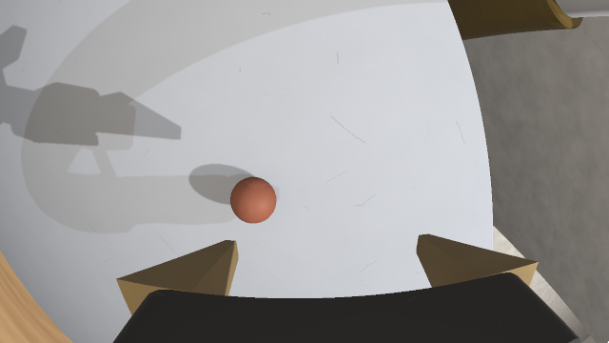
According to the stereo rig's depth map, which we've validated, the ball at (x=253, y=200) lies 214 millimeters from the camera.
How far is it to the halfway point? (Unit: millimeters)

107 mm.

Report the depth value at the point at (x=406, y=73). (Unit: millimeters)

Approx. 213 mm.

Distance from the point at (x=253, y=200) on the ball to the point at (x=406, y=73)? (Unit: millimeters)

Approx. 173 mm.

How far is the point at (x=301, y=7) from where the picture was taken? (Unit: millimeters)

Approx. 195 mm.

